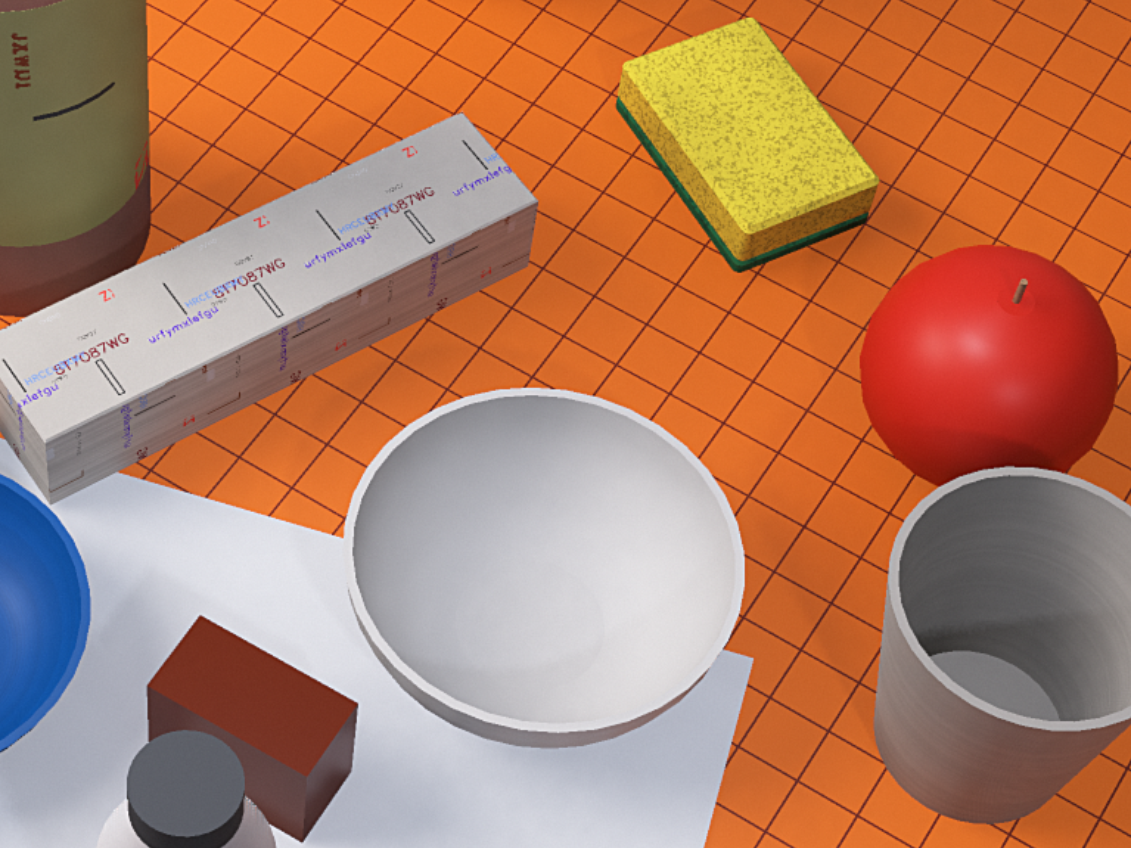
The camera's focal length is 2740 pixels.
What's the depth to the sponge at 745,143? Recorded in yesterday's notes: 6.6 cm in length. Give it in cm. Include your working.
Actual size = 6.6 cm (as stated)
Endpoints: (675, 44), (818, 241)
Size in pixels = sqrt((818 - 675)**2 + (241 - 44)**2) = 243 px
Depth = focal length * actual size / size in pixels = 2740 * 6.6 / 243 = 74.4 cm
